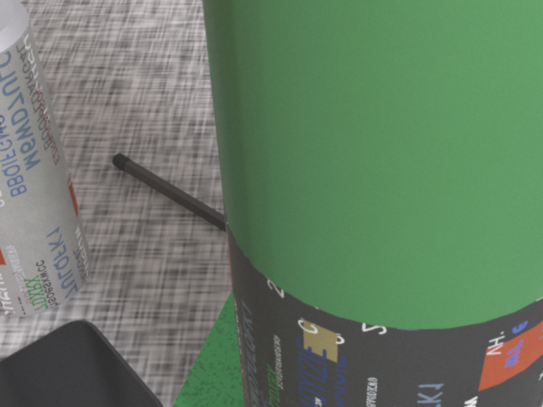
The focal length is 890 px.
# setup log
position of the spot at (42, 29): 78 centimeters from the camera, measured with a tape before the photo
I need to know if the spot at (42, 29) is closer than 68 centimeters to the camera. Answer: no
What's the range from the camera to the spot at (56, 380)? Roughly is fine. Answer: 49 centimeters
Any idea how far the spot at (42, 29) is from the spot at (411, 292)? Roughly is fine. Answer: 61 centimeters
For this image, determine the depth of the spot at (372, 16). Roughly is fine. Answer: 19 centimeters
